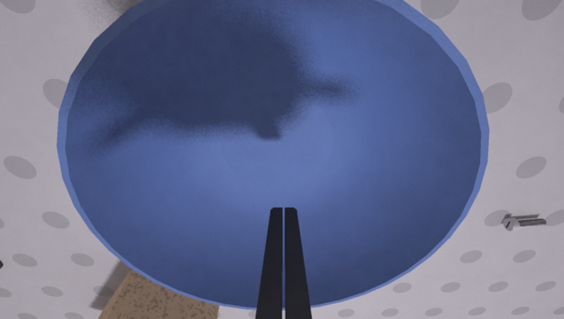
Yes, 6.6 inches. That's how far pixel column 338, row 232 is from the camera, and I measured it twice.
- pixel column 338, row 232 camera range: 6.6 inches
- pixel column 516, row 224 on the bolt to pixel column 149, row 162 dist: 10.1 inches
